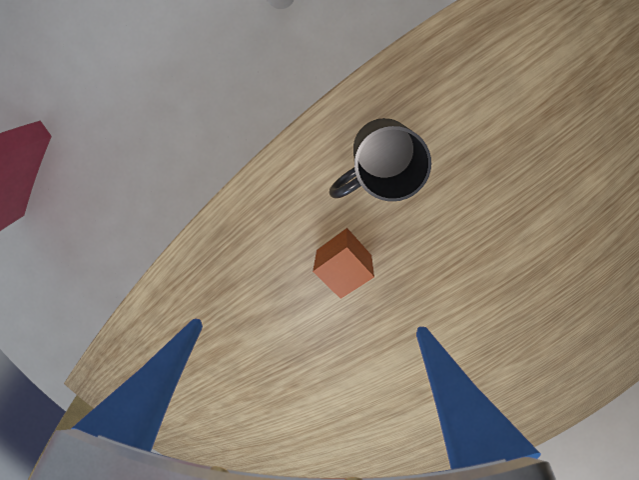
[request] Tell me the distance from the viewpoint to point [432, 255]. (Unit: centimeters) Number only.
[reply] 39.7
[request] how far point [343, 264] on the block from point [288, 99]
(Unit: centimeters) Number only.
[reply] 87.2
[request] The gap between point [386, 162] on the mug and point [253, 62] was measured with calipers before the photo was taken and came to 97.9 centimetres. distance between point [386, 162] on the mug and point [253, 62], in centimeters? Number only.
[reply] 97.9
